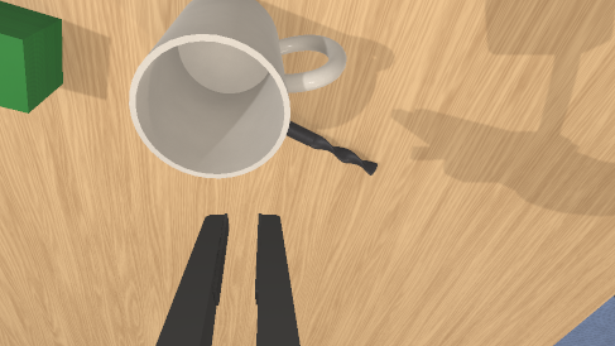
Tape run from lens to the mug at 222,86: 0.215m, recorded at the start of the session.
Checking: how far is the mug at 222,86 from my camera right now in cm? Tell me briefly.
21.5 cm.

